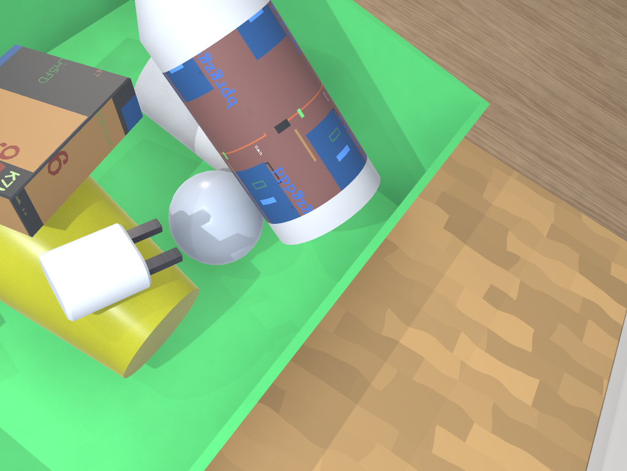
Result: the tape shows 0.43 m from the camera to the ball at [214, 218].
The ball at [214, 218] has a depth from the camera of 0.43 m.
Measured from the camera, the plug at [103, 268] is 0.34 m away.
